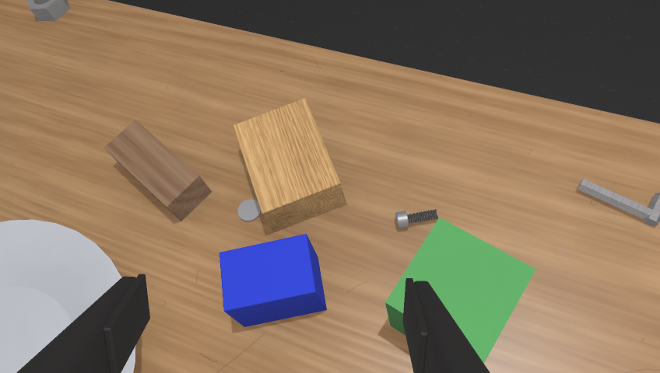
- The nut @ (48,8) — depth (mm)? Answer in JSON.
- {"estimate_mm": 540}
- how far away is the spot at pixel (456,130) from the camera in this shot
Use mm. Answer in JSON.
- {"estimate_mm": 431}
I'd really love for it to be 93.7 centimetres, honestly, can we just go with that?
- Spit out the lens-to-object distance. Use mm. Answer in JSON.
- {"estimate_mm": 431}
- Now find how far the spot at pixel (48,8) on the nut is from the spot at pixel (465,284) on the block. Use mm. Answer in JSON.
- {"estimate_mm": 478}
